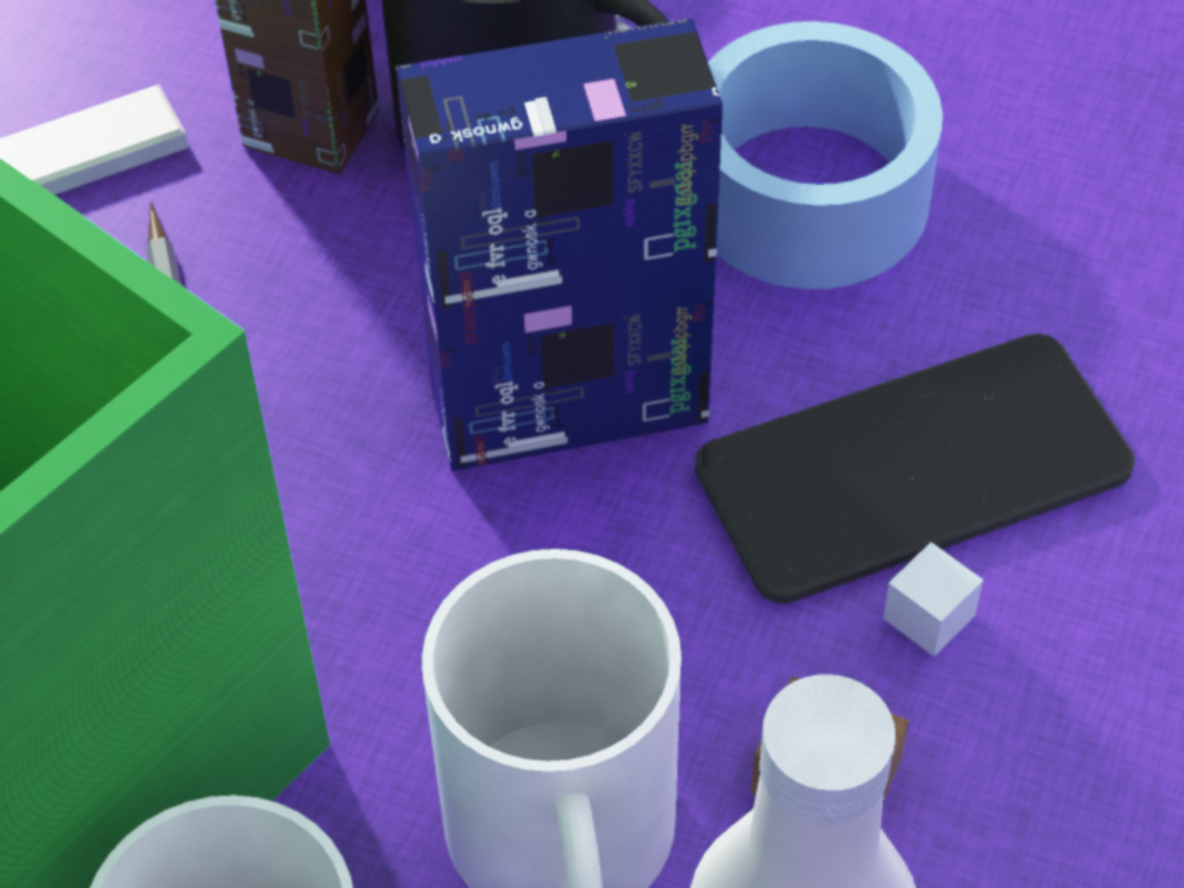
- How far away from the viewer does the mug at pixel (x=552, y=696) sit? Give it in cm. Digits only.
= 79.1
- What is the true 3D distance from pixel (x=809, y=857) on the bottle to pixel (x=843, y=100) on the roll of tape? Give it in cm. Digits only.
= 46.1
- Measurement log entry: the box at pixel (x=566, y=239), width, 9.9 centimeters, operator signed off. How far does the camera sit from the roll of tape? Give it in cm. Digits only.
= 95.3
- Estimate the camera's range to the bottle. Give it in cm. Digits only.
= 56.2
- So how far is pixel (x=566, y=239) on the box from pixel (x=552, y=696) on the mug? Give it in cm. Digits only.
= 15
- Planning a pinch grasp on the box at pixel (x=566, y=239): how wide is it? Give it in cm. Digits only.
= 9.9
